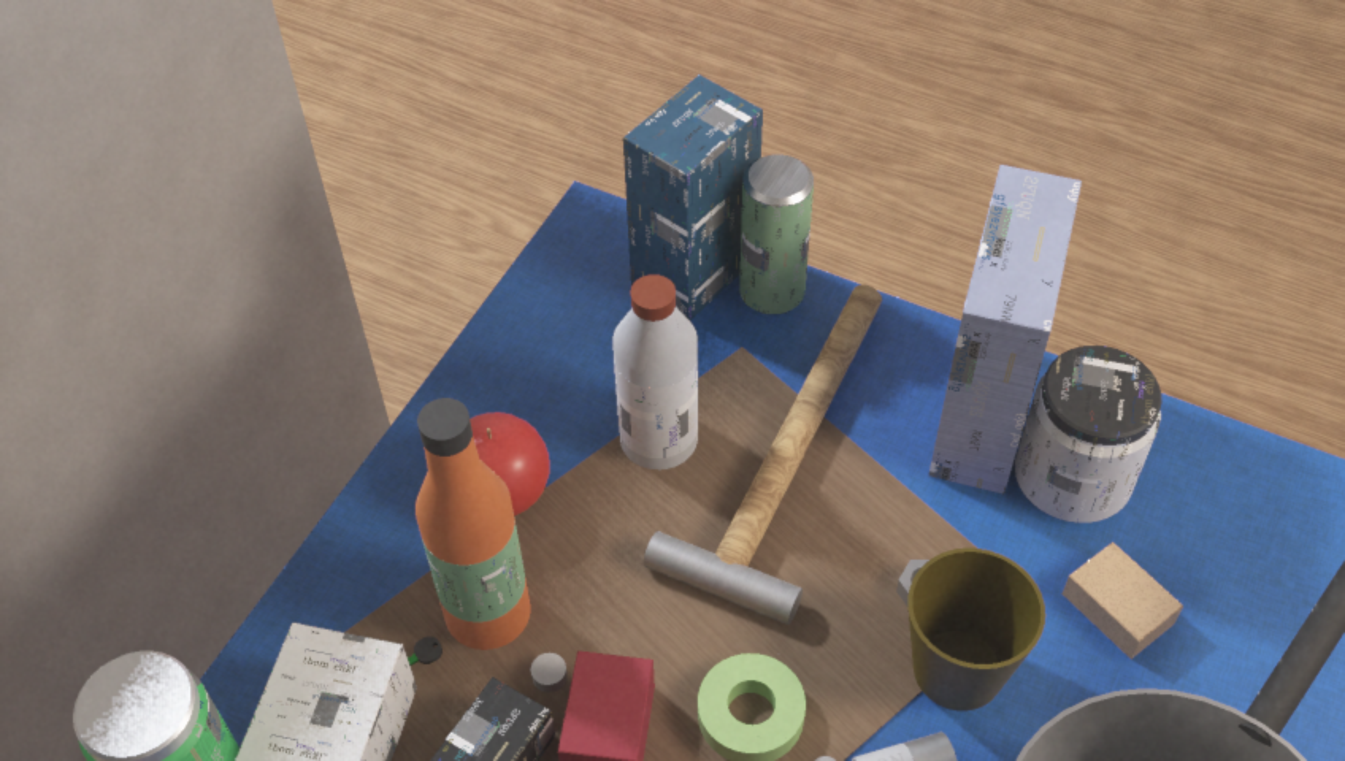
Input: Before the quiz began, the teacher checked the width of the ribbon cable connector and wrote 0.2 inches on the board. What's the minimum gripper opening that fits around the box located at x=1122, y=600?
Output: I'd put it at 2.7 inches.
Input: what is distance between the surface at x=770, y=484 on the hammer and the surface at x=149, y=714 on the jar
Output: About 17.6 inches apart.
